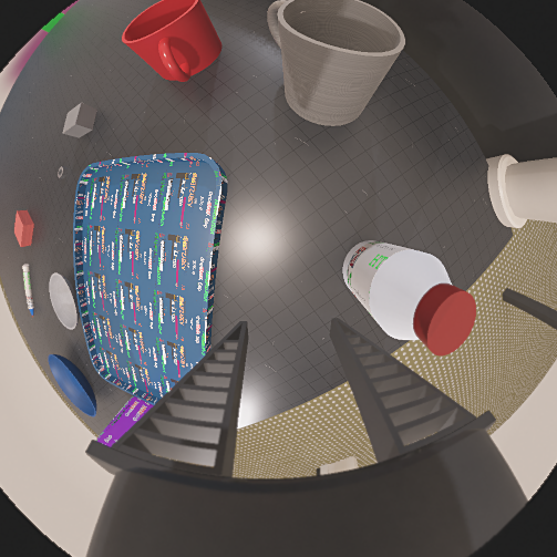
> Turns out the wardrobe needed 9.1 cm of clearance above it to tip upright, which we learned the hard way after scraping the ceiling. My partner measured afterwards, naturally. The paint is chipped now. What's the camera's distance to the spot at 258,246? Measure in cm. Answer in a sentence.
Seen from the camera, the spot at 258,246 lies at a depth of 17.6 cm.
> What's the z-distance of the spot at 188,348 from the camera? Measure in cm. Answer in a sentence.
The camera sees the spot at 188,348 at a depth of 20.4 cm.
